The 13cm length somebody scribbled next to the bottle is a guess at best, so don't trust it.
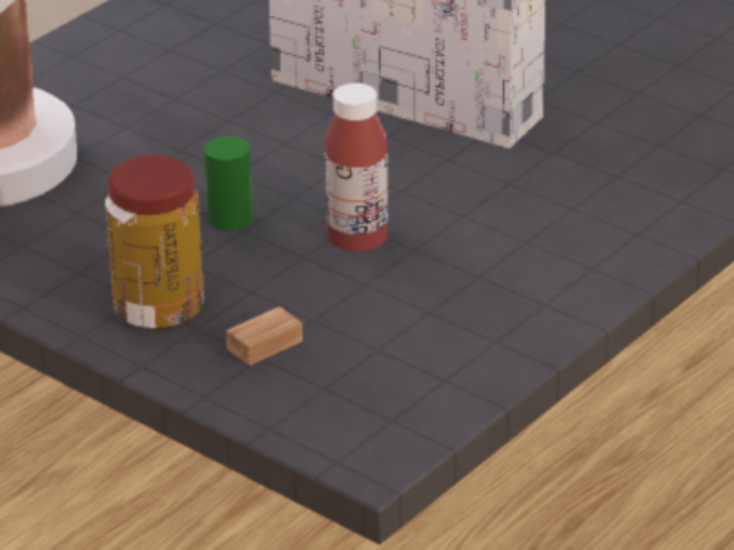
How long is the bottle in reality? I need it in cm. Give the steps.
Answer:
Depth ≈ 197.2 cm
Endpoints: (356, 84), (356, 250)
Apparent span = 250 - 84 = 166 px
Focal length ≈ 2720 px
Actual span = depth · apparent span / focal length = 197.2 · 166 / 2720 = 12.0 cm
